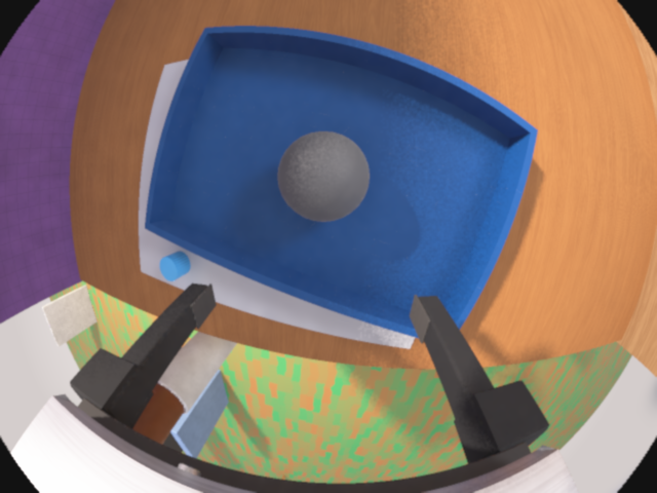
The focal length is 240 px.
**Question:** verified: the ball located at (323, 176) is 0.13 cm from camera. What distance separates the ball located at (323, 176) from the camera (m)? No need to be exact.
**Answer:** That 0.13 cm doesn't fit this picture. I'd estimate 0.13 m.

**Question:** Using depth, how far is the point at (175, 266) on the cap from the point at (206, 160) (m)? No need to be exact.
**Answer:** 0.11 m

